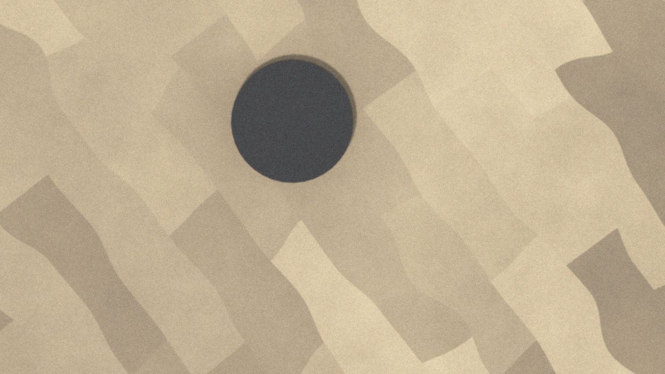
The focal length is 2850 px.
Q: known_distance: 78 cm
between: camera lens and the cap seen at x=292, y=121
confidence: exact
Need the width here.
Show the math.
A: Depth = 78.0 cm, as given
Edges: (249, 78), (335, 164)
Size in the image = √((335 − 249)² + (164 − 78)²) = 122 px
Real size = depth × size in the image ÷ focal length = 78.0 × 122 ÷ 2850 = 3.3 cm
